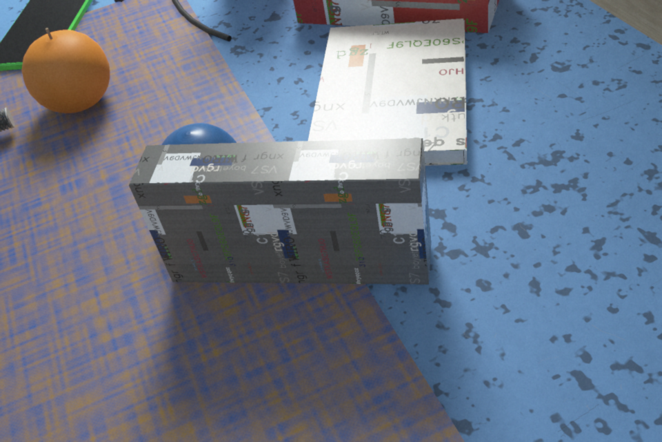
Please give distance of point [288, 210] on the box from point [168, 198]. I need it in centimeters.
7.7
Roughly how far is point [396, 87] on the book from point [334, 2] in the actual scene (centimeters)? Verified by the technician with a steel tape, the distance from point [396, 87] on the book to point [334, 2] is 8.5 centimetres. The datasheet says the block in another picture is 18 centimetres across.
8.5
